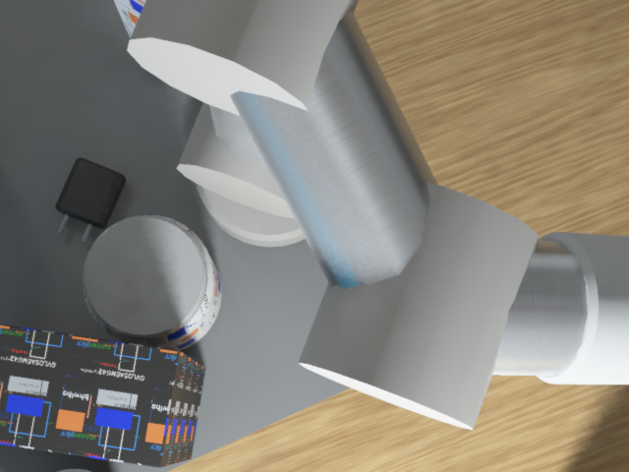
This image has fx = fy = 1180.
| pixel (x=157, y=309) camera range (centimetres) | 76.8 |
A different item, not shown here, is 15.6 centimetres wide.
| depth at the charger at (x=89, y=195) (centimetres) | 87.3 |
